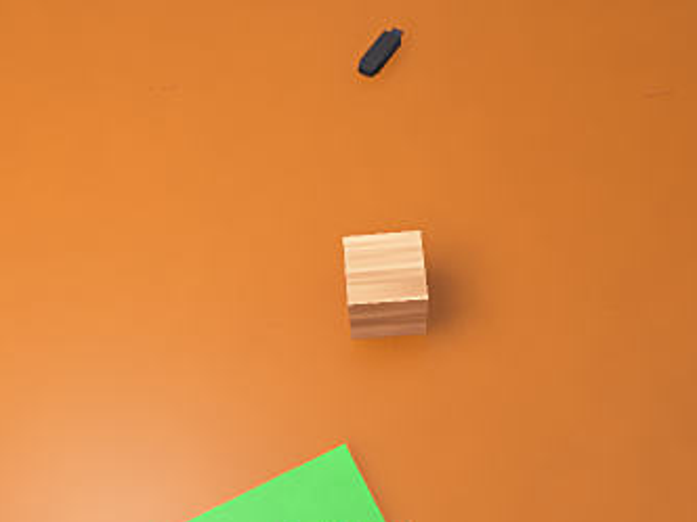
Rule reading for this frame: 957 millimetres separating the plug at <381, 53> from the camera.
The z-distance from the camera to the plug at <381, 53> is 957 millimetres.
